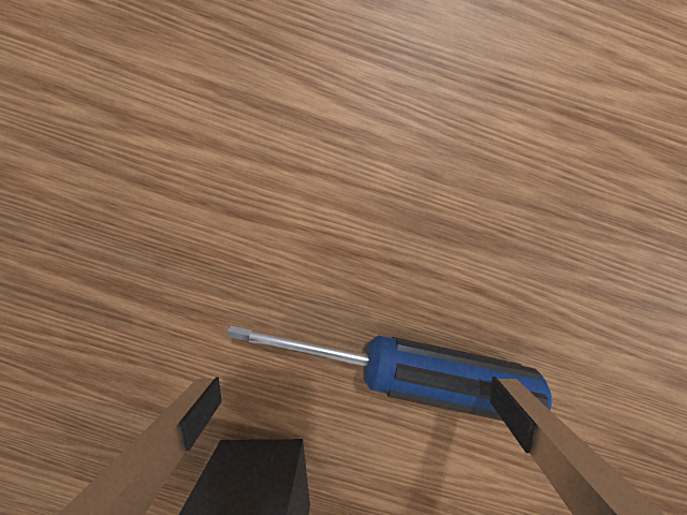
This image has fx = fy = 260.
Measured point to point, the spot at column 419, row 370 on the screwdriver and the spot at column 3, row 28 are 21.3 centimeters apart.
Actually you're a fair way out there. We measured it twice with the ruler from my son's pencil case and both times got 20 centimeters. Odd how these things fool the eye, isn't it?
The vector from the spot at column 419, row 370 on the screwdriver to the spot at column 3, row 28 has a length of 20 centimeters.
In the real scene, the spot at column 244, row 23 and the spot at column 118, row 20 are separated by 4.6 centimeters, point to point.
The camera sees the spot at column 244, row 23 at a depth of 9.4 centimeters.
